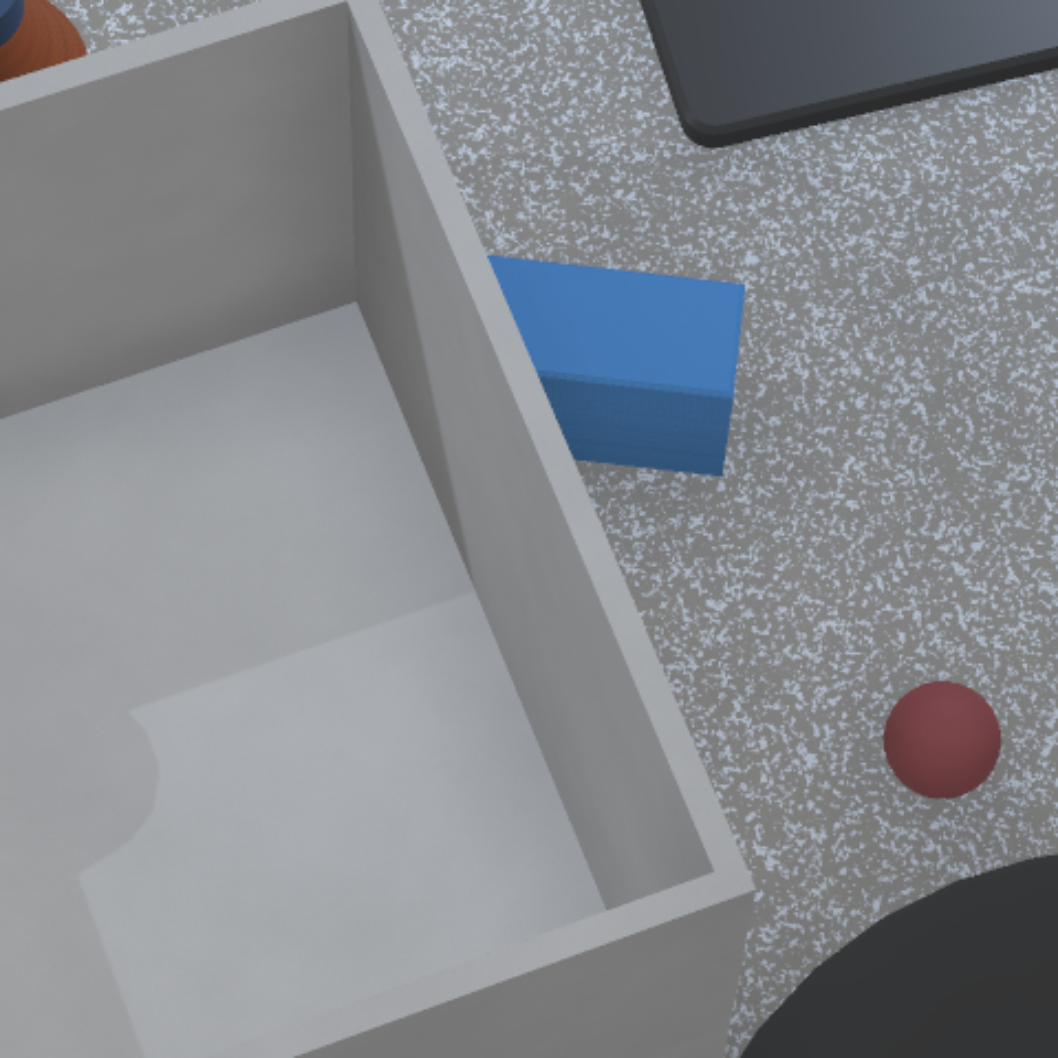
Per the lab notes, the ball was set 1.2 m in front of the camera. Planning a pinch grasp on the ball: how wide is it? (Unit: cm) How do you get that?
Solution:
Distance ≈ 120.0 cm, as given
Opposite edges: (884, 740), (999, 740)
Size in pixels = 999 - 884 = 115 px
Focal length ≈ 4670 px
Actual size = distance × size in pixels / focal length = 120.0 × 115 / 4670 = 3.0 cm
